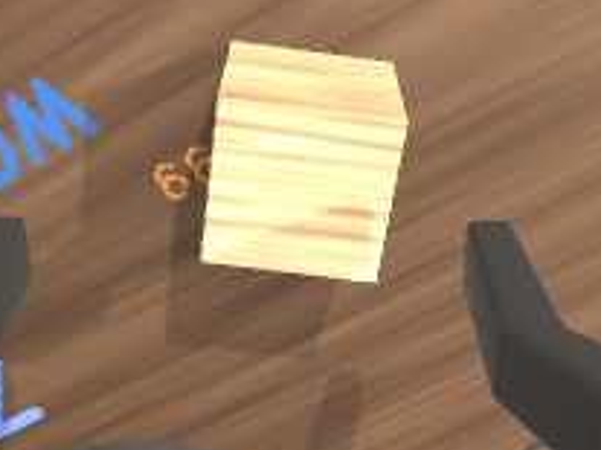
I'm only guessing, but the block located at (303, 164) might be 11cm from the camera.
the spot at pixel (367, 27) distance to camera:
16.8cm.
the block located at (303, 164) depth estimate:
14.7cm.
